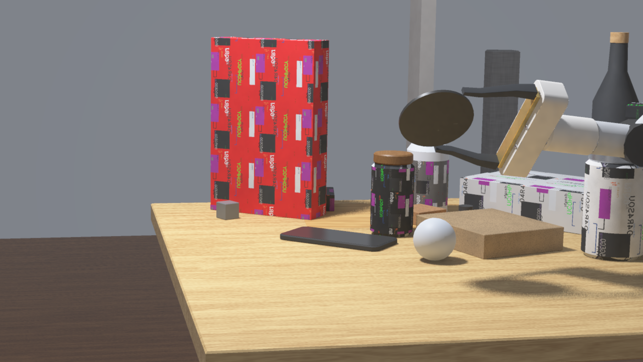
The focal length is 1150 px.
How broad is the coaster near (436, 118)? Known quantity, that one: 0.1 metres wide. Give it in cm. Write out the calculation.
Physical size = 10.0 cm (your figure)
No estimate is needed, so the answer is 10.0 cm.
